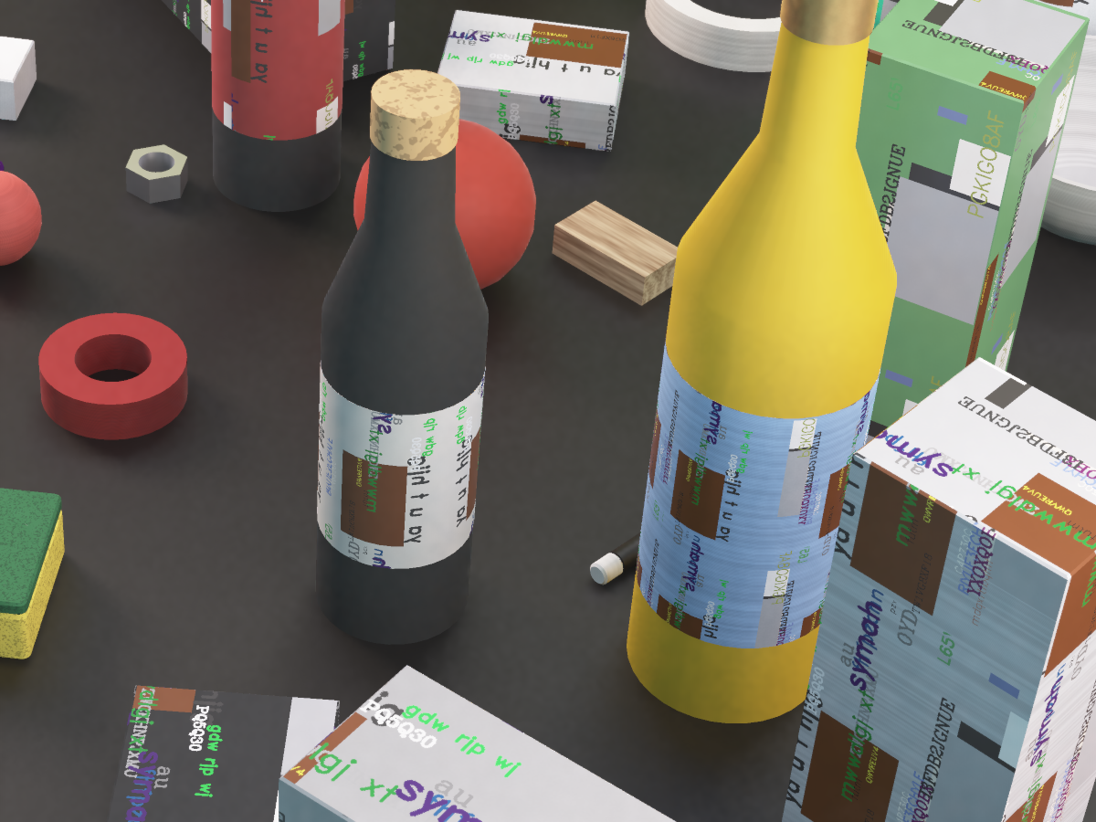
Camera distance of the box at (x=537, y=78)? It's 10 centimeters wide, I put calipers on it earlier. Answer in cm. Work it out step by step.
True size = 10.0 cm (your figure)
Endpoints: (439, 68), (621, 92)
Apparent size = √((621 − 439)² + (92 − 68)²) = 184 px
Focal length ≈ 2620 px
Distance from the camera = focal length × true size ÷ apparent size = 2620 × 10.0 ÷ 184 = 142.4 cm
